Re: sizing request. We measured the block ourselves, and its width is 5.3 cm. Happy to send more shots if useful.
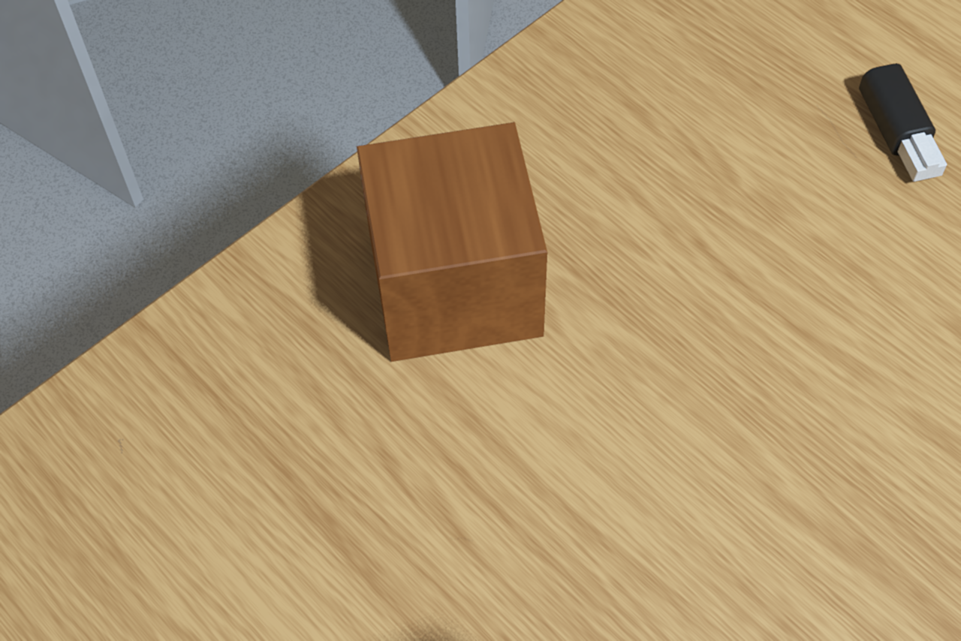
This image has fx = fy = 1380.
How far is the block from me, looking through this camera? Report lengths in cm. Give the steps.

Actual size ~ 5.3 cm (given)
Opposite edges: (373, 254), (541, 226)
Apparent size = sqrt((541 - 373)**2 + (254 - 226)**2) = 170 px
Depth = focal length * actual size / apparent size = 1380 * 5.3 / 170 = 43.0 cm
